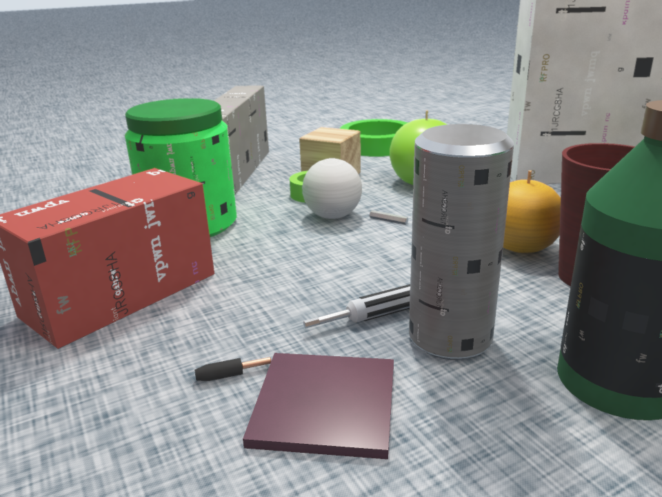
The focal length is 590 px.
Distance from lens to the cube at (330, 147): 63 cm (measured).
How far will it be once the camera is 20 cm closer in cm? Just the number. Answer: 43
